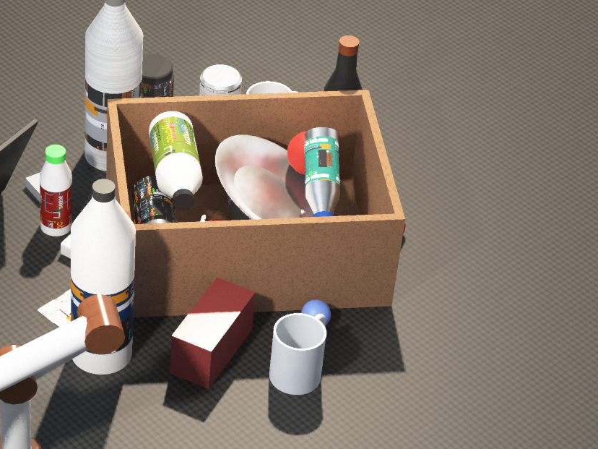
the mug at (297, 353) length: 0.11 meters
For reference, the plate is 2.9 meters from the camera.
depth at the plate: 2.9 meters
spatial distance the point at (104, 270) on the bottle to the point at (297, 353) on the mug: 0.29 meters
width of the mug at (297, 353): 0.07 meters
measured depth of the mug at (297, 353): 2.66 meters
